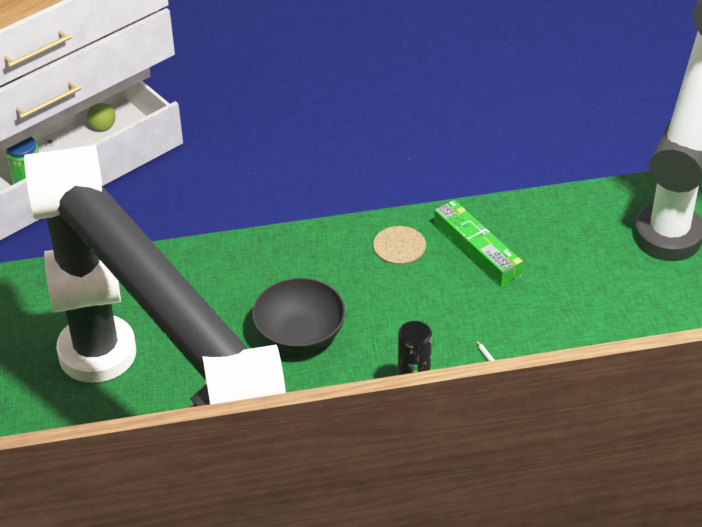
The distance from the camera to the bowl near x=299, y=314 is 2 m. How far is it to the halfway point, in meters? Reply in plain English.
That would be 1 m.
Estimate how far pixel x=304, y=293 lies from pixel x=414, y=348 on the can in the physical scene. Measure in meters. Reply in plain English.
Straight-line distance, pixel x=414, y=348 on the can to pixel x=304, y=293: 0.22 m.
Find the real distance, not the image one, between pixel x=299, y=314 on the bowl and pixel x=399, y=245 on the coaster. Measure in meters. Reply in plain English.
A string stretched from pixel x=299, y=314 on the bowl to pixel x=399, y=245 on the coaster would measure 0.18 m.
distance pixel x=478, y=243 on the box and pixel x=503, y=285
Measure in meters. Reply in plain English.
The direct distance between pixel x=478, y=243 on the box and pixel x=503, y=285 works out to 0.07 m.
